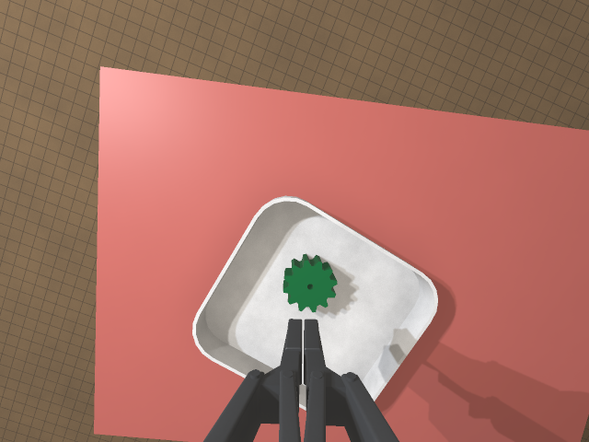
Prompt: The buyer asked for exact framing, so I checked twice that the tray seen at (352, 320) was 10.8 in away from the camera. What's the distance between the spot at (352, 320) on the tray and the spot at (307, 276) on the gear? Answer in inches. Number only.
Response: 3.1

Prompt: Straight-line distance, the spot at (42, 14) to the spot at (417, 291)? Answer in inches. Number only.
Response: 17.2

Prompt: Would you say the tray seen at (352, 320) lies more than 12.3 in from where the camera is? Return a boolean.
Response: false

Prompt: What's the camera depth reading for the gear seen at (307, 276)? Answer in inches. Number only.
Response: 9.6

